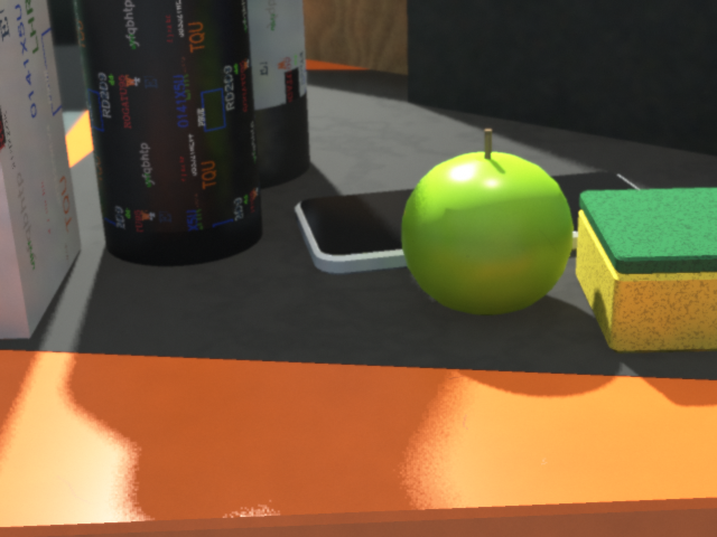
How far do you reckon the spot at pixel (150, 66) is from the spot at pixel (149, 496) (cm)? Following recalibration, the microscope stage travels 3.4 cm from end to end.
Roughly 18 cm in a straight line.

